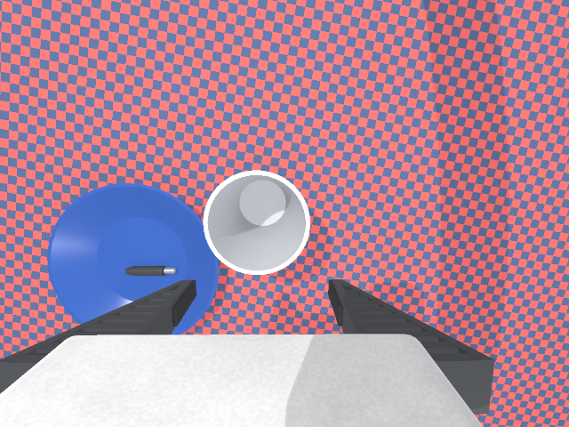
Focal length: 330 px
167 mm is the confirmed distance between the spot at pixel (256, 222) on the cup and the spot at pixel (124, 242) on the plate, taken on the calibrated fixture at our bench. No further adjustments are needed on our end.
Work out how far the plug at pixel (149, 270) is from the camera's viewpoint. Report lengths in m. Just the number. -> 0.409
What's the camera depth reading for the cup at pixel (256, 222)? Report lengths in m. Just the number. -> 0.413
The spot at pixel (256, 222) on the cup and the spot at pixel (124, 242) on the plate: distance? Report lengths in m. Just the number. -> 0.167
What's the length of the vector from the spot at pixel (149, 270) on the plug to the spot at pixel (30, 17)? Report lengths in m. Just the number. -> 0.315
